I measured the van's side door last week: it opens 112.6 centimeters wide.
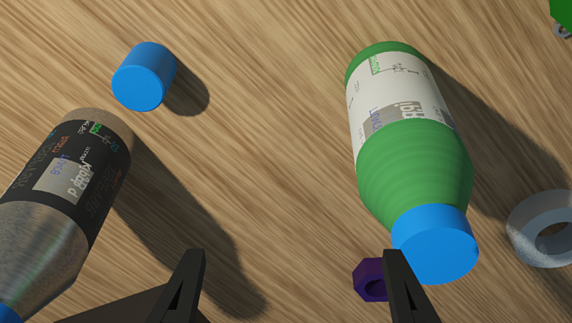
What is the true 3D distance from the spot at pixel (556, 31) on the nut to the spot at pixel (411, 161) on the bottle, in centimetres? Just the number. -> 14.3
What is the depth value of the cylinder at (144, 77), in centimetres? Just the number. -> 26.7
